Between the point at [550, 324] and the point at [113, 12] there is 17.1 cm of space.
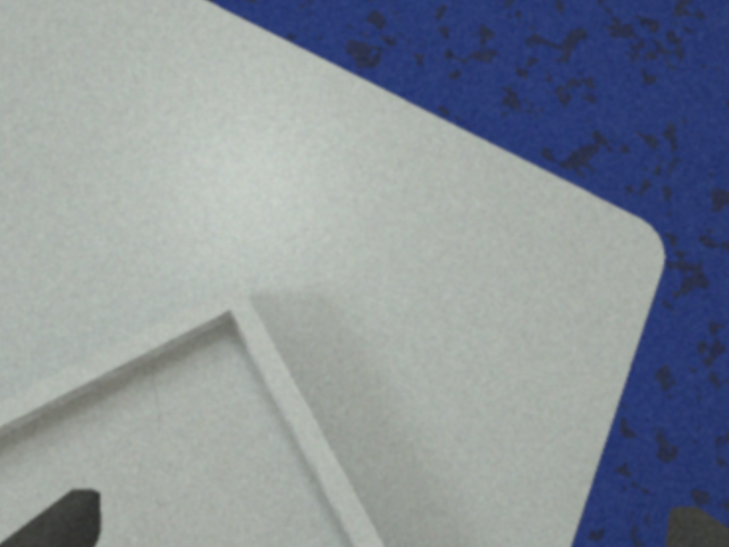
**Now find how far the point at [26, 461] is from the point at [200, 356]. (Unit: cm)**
5.1

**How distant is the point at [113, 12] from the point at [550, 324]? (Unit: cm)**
17.1

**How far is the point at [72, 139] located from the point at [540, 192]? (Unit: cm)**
14.8

